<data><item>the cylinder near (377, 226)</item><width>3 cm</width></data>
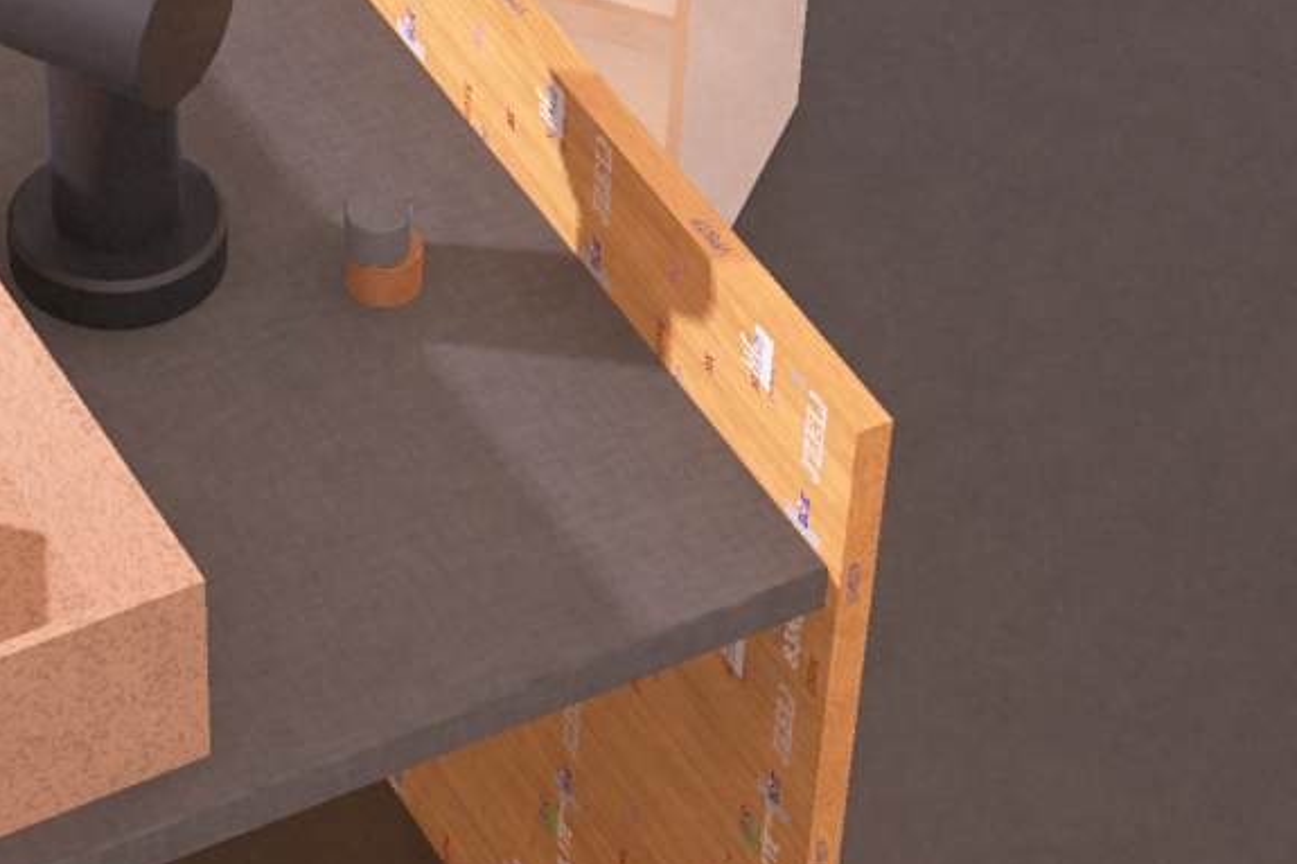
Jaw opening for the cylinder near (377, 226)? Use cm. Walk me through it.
True span ≈ 3.0 cm (given)
Answer: 3.0 cm
